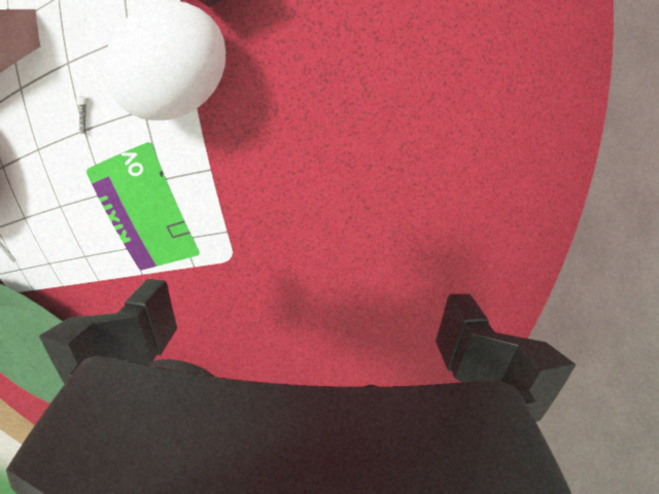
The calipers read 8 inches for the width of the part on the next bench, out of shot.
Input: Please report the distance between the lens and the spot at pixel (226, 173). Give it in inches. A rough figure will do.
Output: 7 inches
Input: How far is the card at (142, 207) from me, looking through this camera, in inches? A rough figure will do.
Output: 7 inches
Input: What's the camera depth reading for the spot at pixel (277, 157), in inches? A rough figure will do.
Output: 7 inches
